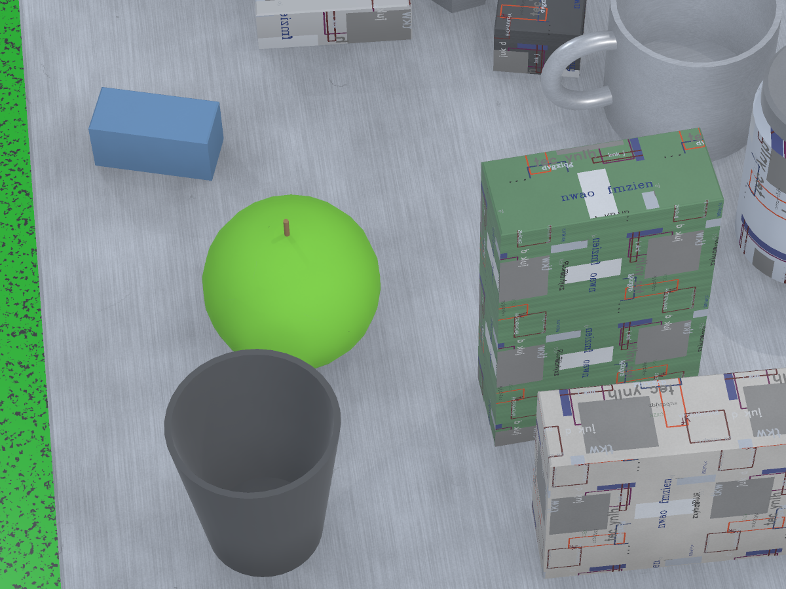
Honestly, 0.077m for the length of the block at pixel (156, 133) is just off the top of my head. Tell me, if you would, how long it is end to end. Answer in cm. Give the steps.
Depth ≈ 124.9 cm
Opposite edges: (89, 124), (222, 142)
Span in pixels = √((222 − 89)² + (142 − 124)²) = 134 px
Focal length ≈ 2490 px
Real span = depth × span in pixels / focal length = 124.9 × 134 / 2490 = 6.7 cm
